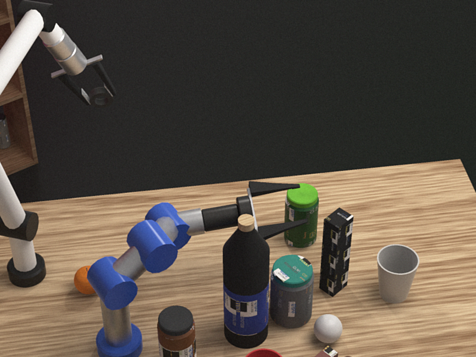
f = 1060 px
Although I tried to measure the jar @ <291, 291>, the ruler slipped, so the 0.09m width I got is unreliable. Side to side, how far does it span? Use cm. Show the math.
Depth ≈ 208.8 cm
Edge pixels: (270, 290), (313, 292)
Span in pixels = √((313 − 270)² + (292 − 290)²) = 43 px
True span = depth × span in pixels ÷ focal length = 208.8 × 43 ÷ 1060 = 8.5 cm
